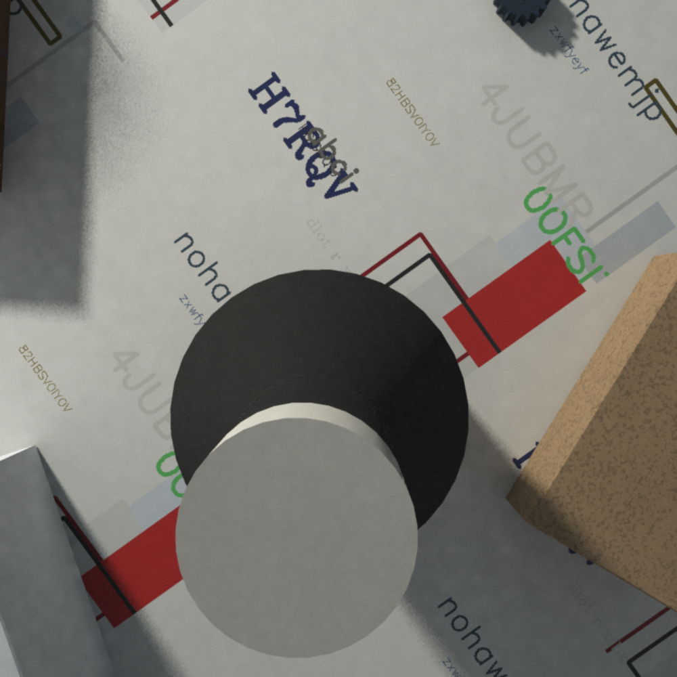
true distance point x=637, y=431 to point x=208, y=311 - 196 mm
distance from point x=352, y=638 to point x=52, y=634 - 293 mm
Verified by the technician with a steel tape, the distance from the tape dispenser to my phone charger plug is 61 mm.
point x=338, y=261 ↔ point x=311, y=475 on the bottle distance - 304 mm
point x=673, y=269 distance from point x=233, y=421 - 258 mm
